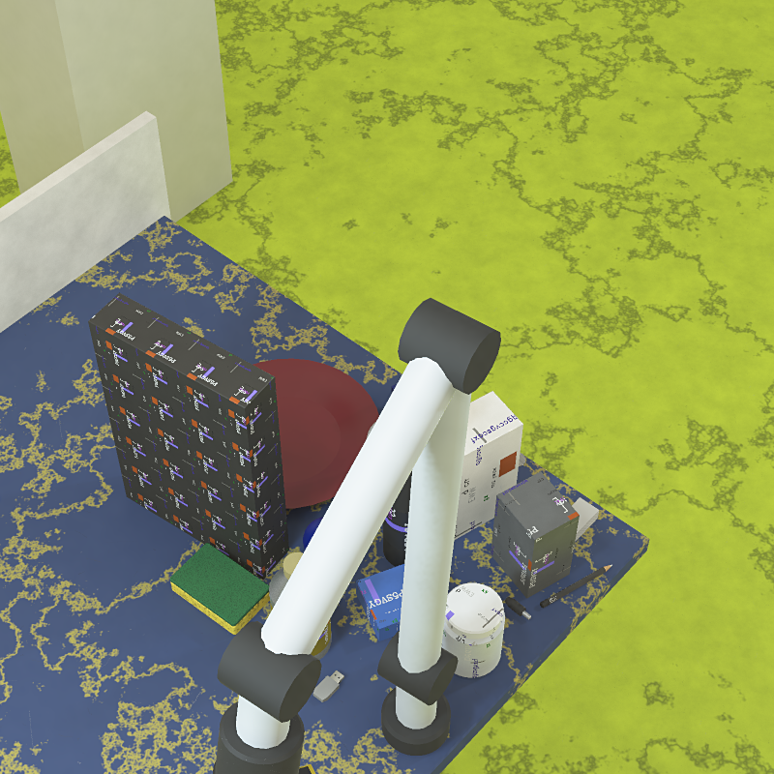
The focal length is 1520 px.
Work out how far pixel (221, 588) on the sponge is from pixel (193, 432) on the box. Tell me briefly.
Just about 0.2 meters.

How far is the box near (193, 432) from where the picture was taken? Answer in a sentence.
It's about 1.7 meters away.

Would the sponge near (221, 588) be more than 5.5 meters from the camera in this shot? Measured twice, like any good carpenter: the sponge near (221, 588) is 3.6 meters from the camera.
no

